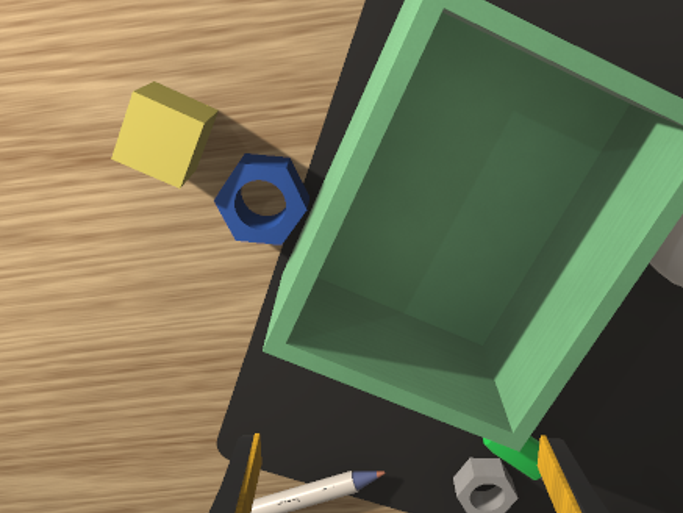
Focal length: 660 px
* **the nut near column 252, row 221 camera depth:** 0.27m
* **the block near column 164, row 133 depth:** 0.24m
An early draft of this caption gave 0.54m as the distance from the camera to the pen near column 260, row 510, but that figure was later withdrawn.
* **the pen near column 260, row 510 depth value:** 0.328m
